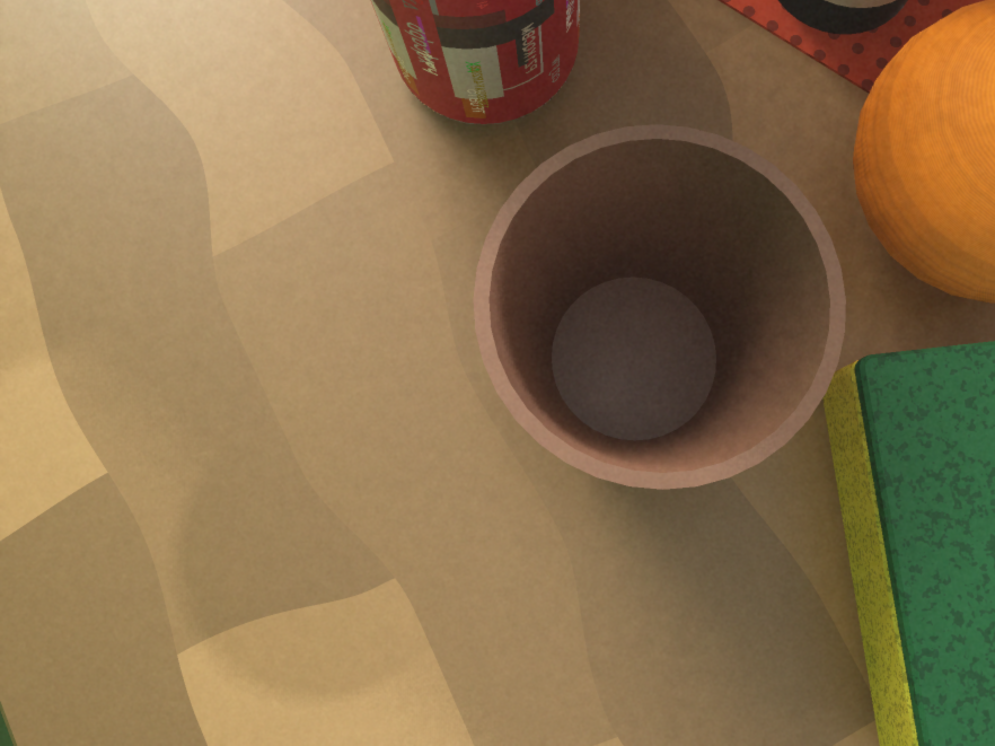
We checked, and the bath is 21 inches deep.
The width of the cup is 2.8 inches.
